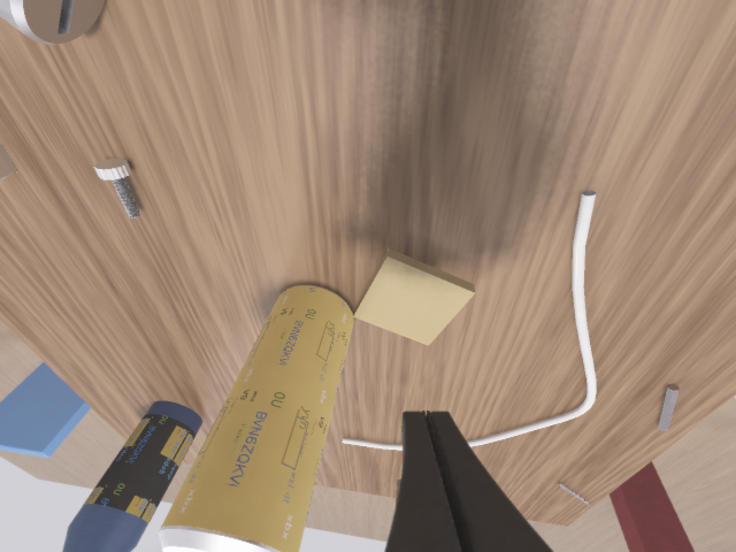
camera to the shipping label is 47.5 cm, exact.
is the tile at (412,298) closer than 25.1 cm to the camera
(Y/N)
Y
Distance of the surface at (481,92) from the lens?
13.2 cm
